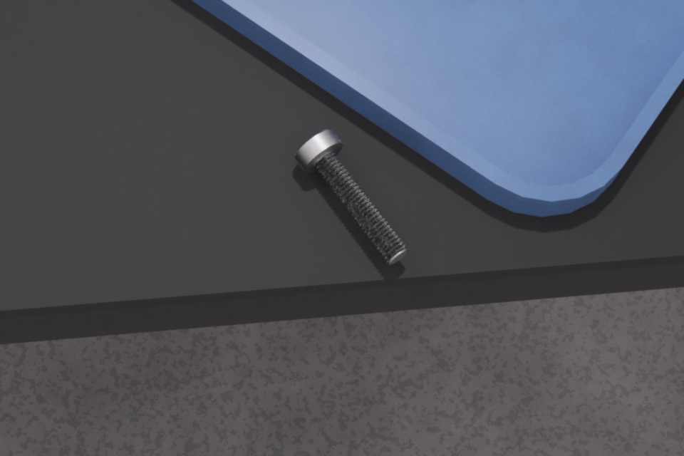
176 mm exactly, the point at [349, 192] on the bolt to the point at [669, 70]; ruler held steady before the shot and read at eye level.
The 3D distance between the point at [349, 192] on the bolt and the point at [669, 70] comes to 176 mm.
